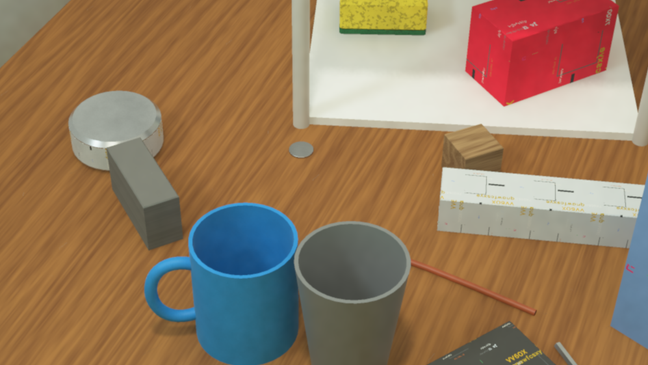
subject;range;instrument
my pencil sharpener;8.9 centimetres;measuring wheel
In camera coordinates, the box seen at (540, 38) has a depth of 114.9 centimetres.
